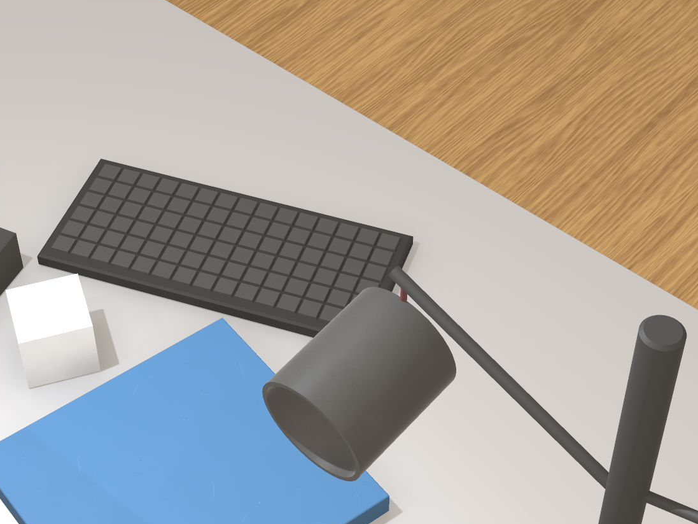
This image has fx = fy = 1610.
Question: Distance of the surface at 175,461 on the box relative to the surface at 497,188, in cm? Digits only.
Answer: 159.1

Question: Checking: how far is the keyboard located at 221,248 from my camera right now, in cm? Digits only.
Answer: 139.3

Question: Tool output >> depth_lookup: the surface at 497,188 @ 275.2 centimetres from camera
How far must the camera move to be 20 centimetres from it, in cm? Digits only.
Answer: 255.2

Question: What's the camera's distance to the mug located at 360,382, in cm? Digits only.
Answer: 86.1

